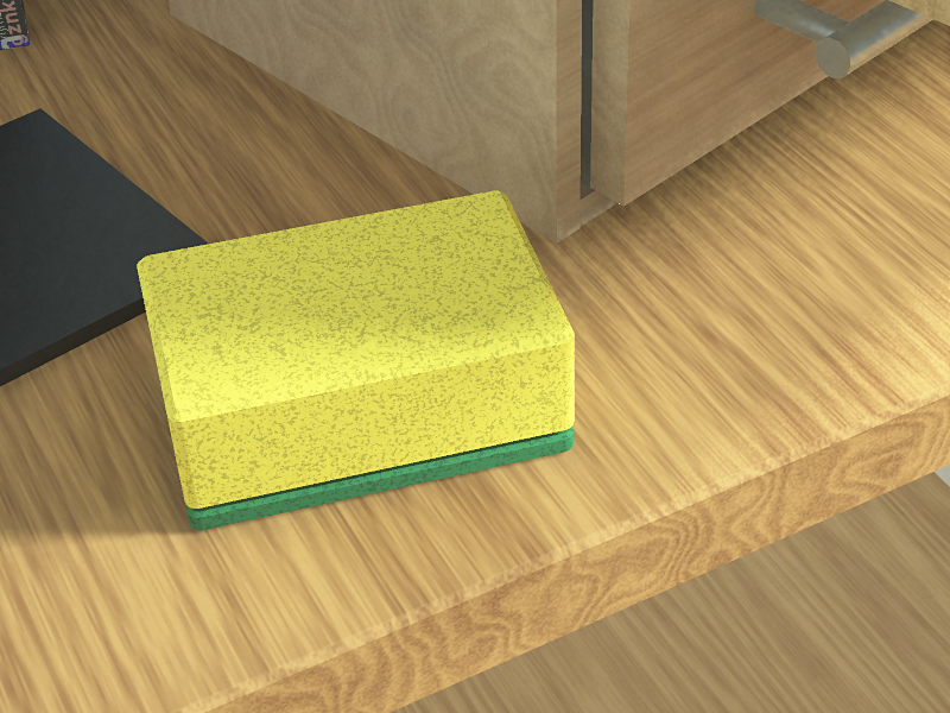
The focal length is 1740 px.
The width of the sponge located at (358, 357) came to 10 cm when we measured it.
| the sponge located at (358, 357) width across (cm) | 10 |
